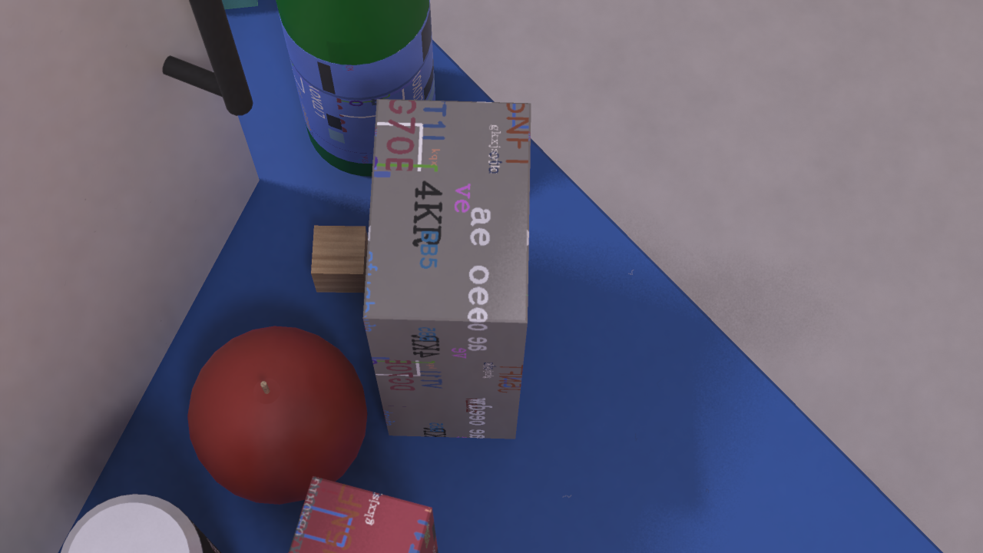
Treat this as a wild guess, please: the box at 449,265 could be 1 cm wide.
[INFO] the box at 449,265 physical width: 6 cm.
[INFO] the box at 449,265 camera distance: 51.3 cm.
